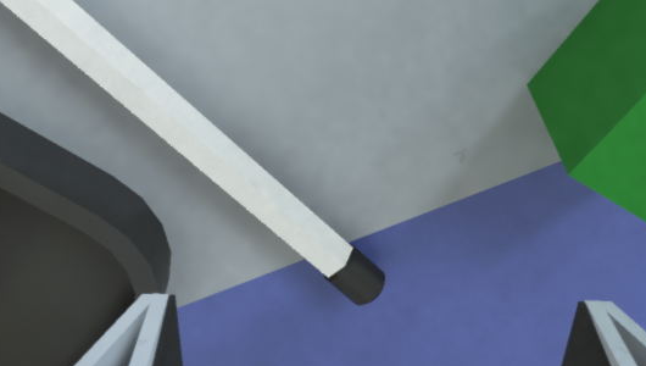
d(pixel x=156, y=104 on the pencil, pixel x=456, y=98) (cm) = 6
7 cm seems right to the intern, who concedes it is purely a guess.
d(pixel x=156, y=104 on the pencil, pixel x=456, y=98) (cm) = 6
